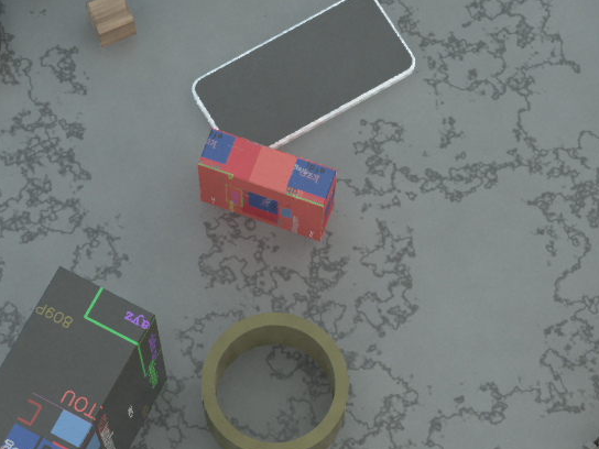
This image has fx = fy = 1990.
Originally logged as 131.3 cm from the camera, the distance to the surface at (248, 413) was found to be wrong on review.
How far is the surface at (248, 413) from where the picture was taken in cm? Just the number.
128.6

